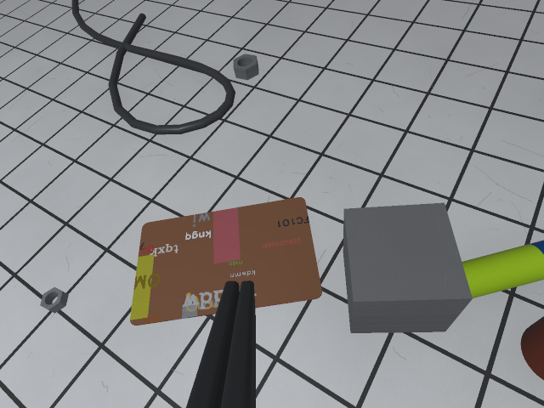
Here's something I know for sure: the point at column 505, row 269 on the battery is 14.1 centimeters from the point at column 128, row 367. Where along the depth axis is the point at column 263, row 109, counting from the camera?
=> 21.2 centimeters
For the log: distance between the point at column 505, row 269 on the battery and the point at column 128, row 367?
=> 14.1 centimeters
